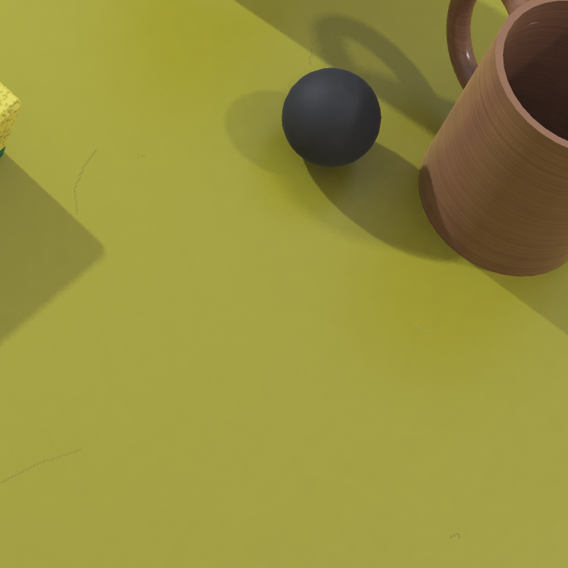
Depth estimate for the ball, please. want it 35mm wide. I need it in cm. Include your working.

True size: about 3.7 cm
Edges: (287, 95), (374, 139)
Size in the image = sqrt((374 - 287)^2 + (139 - 95)^2) = 97 px
Focal length: about 2560 px
Depth = focal length * true size / size in the image = 2560 * 3.7 / 97 = 97.6 cm
